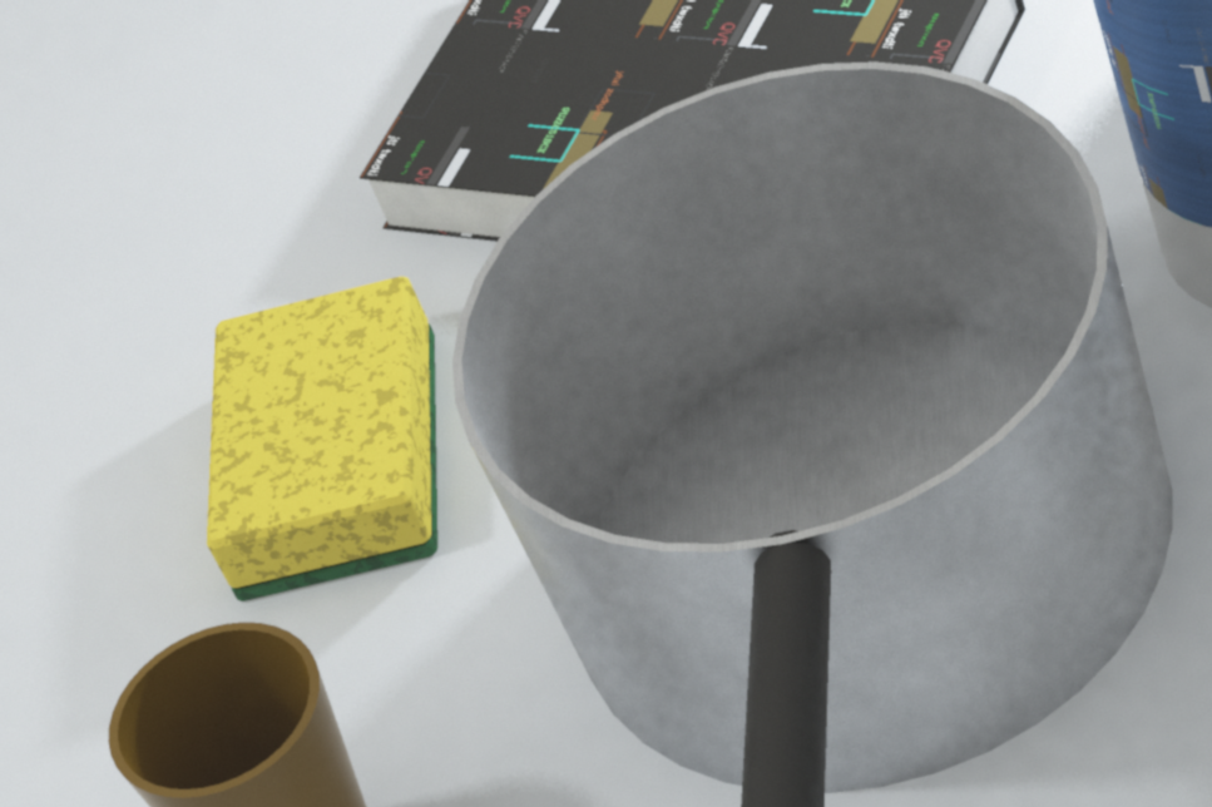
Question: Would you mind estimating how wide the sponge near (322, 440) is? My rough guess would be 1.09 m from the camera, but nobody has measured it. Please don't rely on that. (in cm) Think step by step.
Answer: Depth ≈ 133.5 cm
Endpoints: (210, 440), (435, 437)
Size in pixels = √((435 − 210)² + (440 − 437)²) = 225 px
Focal length ≈ 4020 px
Physical size = depth × size in pixels ÷ focal length = 133.5 × 225 ÷ 4020 = 7.5 cm
